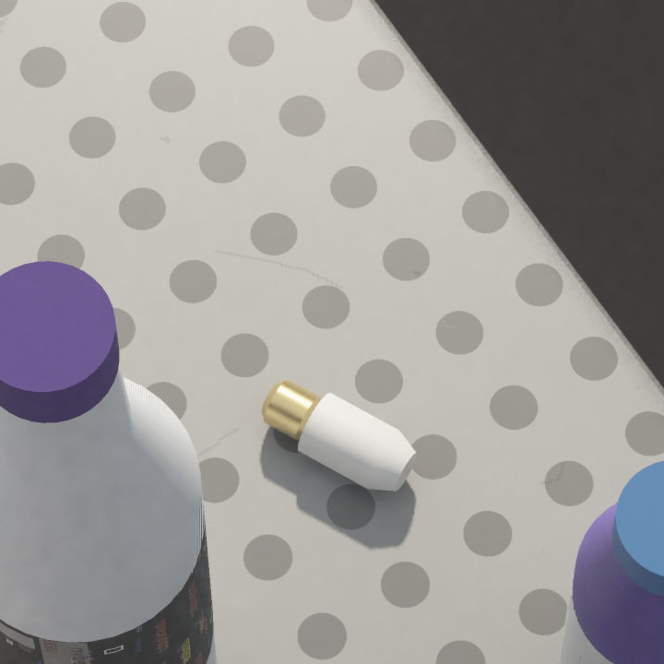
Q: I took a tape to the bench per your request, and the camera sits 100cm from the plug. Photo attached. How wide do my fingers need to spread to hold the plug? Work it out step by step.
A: Distance = 100.0 cm (as stated)
Edges: (322, 463), (353, 405)
Size in the image = sqrt((353 - 322)^2 + (463 - 405)^2) = 66 px
Focal length: about 3780 px
Physical size = distance * size in the image / focal length = 100.0 * 66 / 3780 = 1.7 cm
